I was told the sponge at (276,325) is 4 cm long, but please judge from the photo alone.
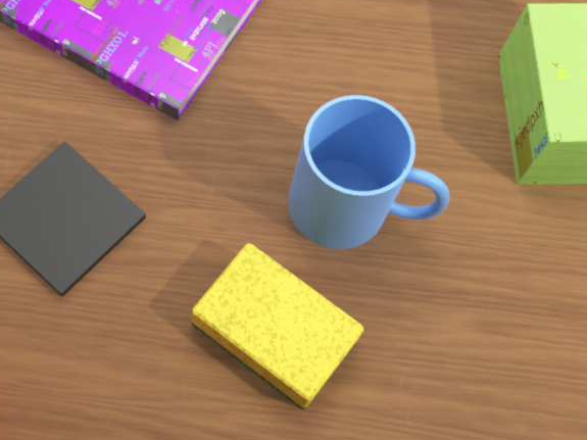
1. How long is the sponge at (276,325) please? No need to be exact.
It's 11 cm long.
